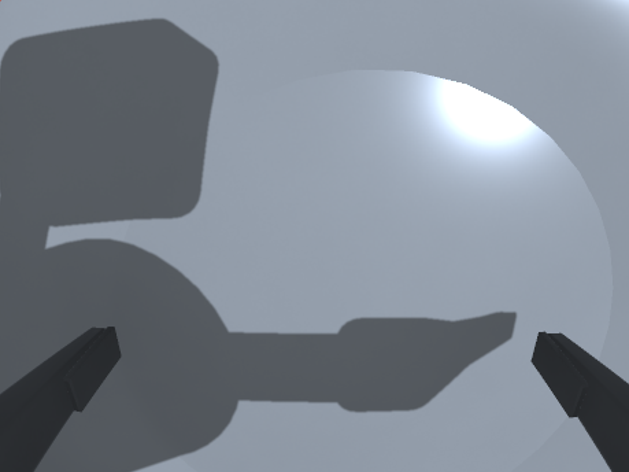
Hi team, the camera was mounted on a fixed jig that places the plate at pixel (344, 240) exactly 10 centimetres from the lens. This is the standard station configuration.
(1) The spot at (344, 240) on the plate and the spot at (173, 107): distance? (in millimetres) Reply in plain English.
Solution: I get 49 millimeters.
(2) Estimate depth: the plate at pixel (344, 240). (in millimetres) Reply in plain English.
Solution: 100 millimeters from the camera.
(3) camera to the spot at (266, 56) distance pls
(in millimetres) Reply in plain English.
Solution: 86 millimeters from the camera.
